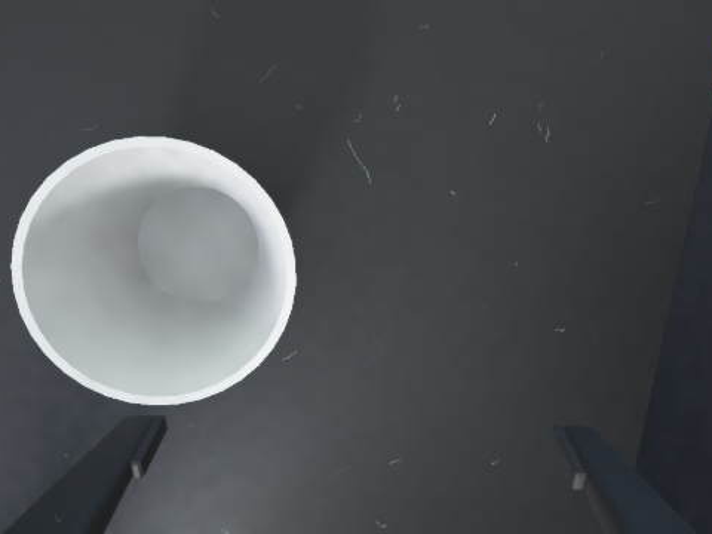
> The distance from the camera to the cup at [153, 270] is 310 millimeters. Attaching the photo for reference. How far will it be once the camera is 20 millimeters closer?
290 millimeters
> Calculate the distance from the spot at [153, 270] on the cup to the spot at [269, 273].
around 90 millimeters
